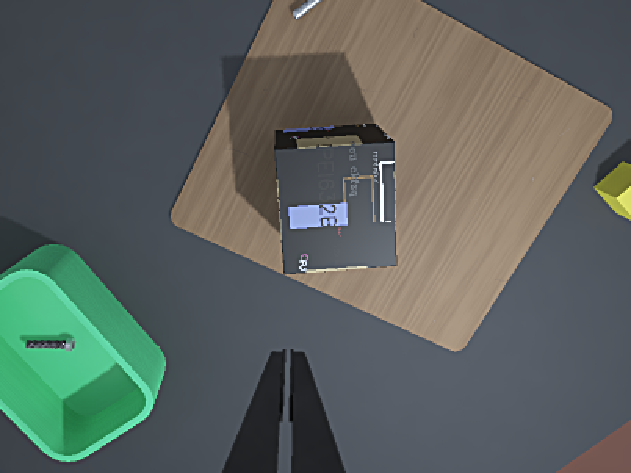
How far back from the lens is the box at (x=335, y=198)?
40 cm
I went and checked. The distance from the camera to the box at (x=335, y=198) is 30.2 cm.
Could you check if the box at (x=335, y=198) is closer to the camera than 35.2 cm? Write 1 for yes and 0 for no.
1
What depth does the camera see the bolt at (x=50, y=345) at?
38.4 cm
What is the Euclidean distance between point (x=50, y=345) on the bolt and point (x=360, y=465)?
25.6 cm
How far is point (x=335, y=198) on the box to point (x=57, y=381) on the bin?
25.9 cm
